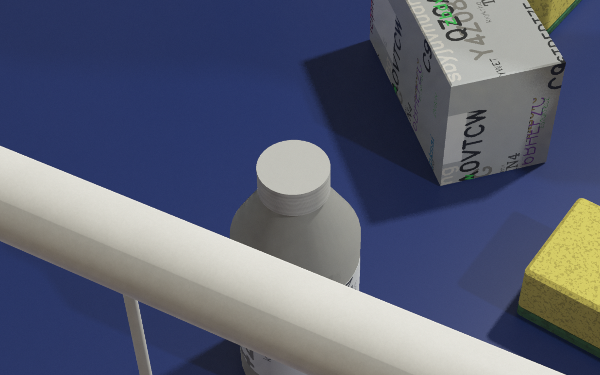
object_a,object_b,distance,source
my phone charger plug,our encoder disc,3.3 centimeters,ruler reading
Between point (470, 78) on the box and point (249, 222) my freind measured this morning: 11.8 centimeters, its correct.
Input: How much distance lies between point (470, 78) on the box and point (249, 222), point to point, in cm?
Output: 11.8
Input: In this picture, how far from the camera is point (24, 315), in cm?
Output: 44.6
